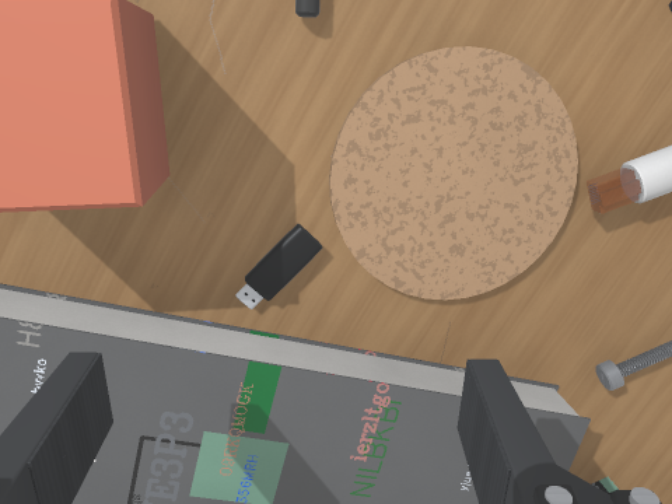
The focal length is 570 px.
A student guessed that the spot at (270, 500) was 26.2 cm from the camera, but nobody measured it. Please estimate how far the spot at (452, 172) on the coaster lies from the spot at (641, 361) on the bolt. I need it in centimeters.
11.6
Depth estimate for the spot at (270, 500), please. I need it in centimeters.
20.9
